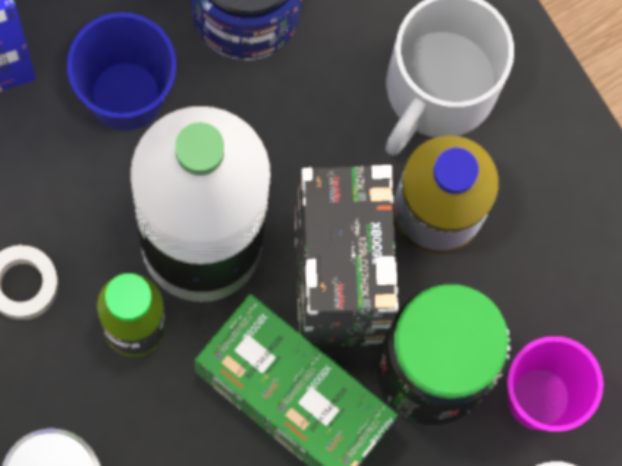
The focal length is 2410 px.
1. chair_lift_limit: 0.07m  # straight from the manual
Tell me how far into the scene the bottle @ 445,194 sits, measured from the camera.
The bottle @ 445,194 has a depth from the camera of 1.65m.
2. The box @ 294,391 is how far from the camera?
The z-distance from the camera to the box @ 294,391 is 1.67m.
